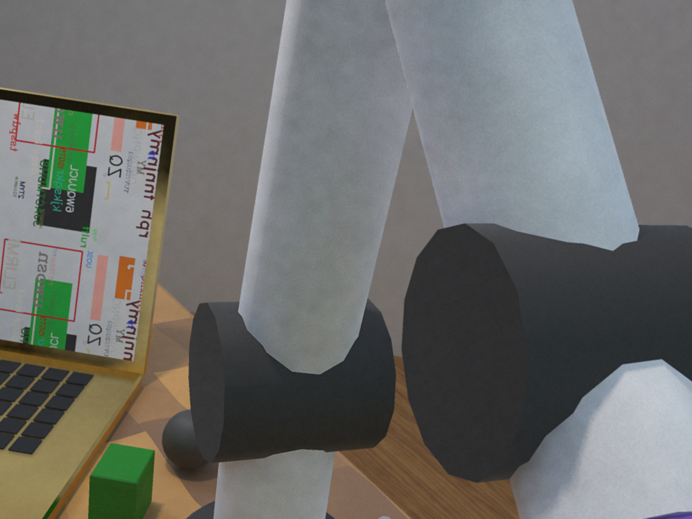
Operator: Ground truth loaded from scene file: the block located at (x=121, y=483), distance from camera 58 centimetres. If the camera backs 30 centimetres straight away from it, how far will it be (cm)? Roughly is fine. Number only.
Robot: 88
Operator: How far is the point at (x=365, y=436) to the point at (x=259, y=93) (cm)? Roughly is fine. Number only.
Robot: 259
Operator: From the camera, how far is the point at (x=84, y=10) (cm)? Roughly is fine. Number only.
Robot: 301
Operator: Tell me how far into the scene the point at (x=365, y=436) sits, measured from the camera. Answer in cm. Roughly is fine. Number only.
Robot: 49
